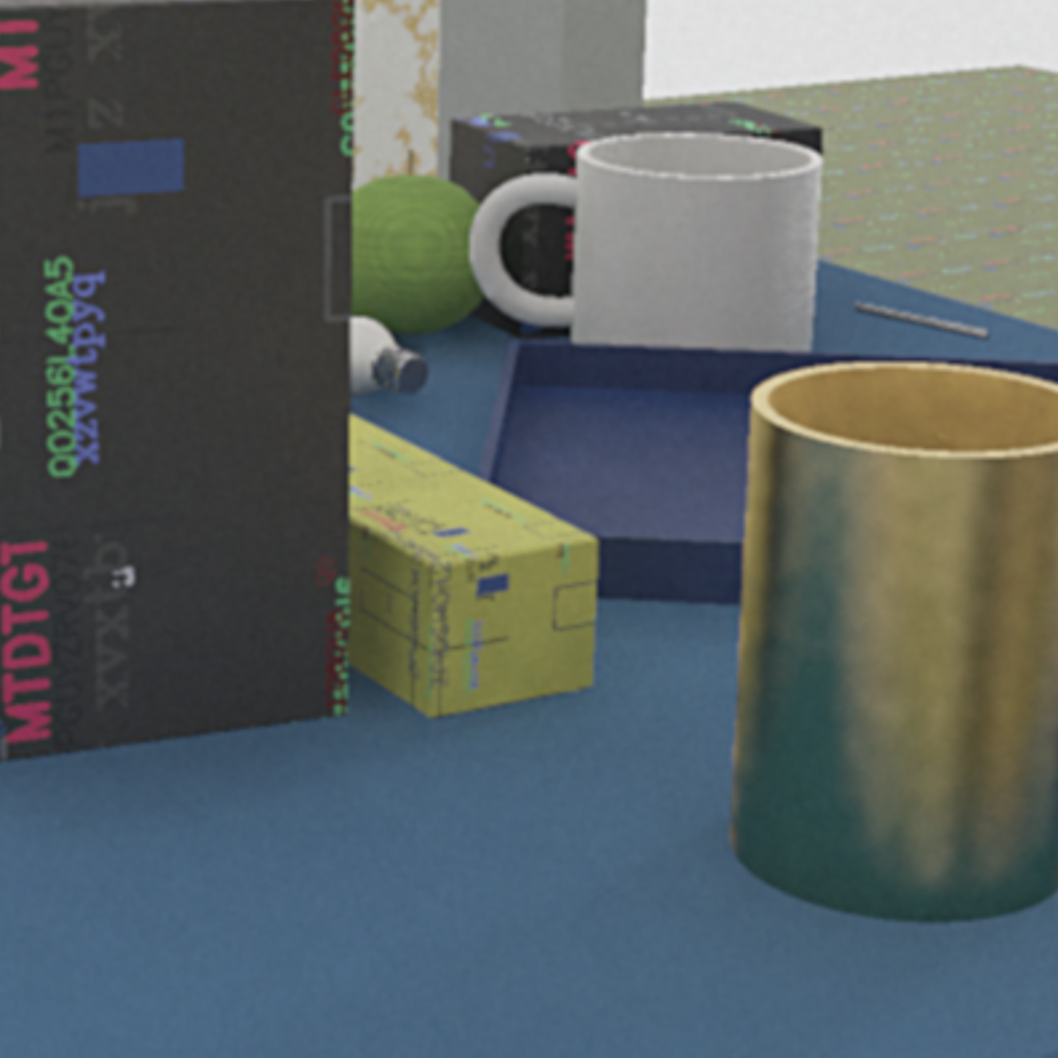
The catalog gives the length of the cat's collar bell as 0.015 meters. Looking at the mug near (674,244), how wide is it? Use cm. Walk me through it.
Depth ≈ 97.3 cm
Edges: (471, 232), (815, 245)
Size in pixels = √((815 - 471)² + (245 - 232)²) = 344 px
Focal length ≈ 2830 px
Real size = depth · size in pixels / focal length = 97.3 · 344 / 2830 = 11.8 cm
